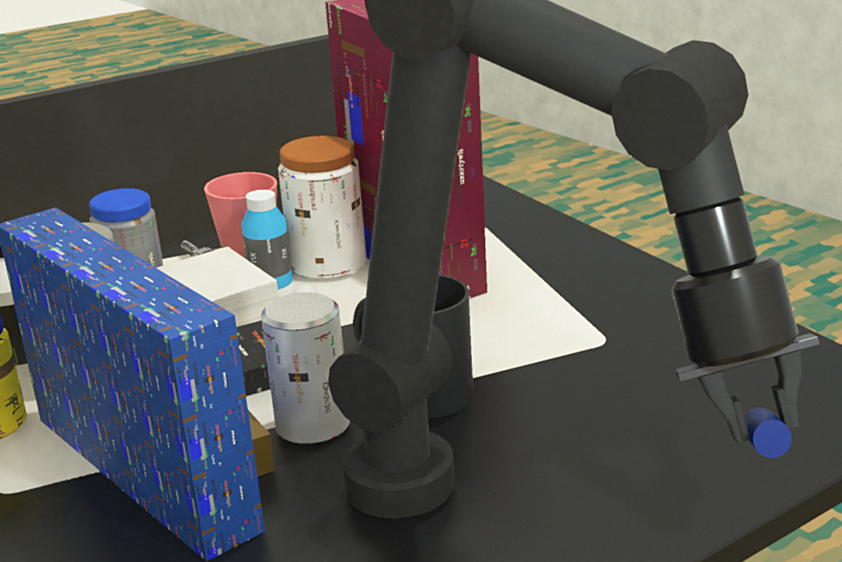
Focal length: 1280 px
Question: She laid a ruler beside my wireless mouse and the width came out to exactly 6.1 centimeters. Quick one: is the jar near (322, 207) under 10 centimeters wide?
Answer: yes

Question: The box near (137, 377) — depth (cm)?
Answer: 96

